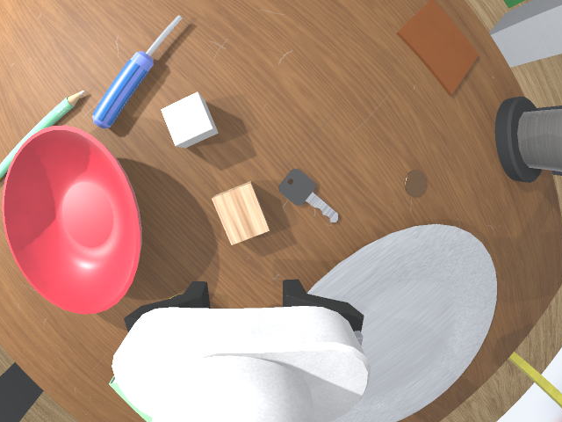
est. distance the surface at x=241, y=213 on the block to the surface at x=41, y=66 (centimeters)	23.4
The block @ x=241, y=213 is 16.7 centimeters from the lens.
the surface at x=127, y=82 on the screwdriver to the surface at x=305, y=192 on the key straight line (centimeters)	14.7
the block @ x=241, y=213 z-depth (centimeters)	16.7
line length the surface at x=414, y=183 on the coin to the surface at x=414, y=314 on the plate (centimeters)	12
